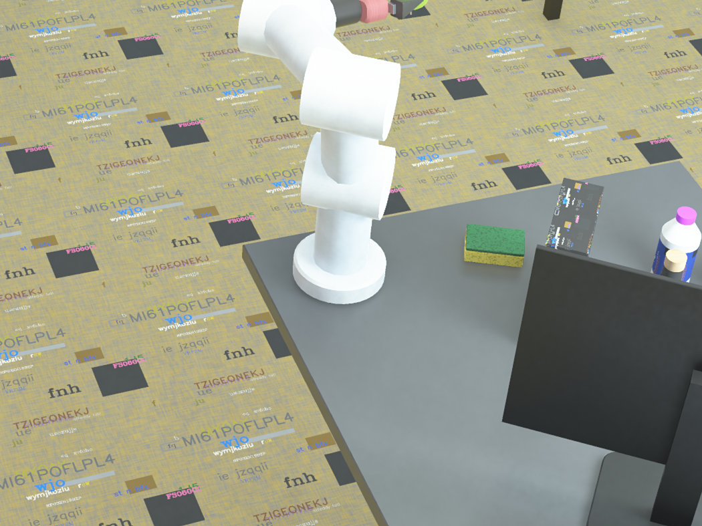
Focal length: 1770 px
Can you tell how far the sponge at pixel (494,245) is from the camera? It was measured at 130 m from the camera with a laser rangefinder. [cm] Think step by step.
130 m can't be right, so I'll go by the picture.
True size ≈ 9.3 cm
Edges: (465, 242), (524, 249)
Size in pixels = sqrt((524 - 465)^2 + (249 - 242)^2) = 59 px
Depth = focal length * true size / size in pixels = 1770 * 9.3 / 59 = 279.0 cm
